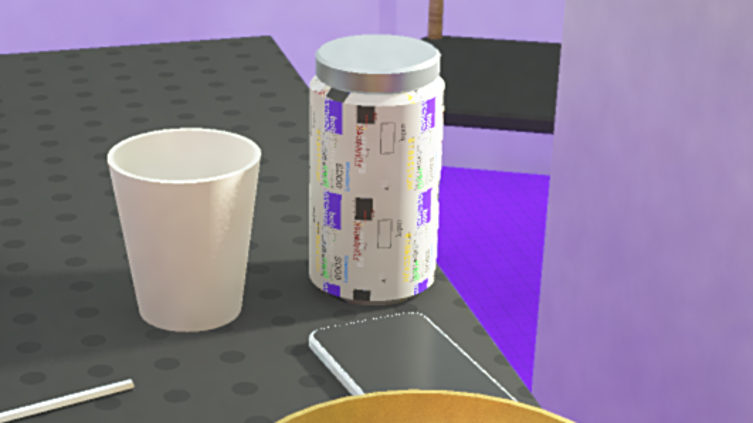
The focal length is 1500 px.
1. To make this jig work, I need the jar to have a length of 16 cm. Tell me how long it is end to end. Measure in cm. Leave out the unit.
16.2
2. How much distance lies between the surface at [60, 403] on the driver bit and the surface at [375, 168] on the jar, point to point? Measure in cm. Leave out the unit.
23.2
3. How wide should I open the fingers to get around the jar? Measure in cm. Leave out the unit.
7.7
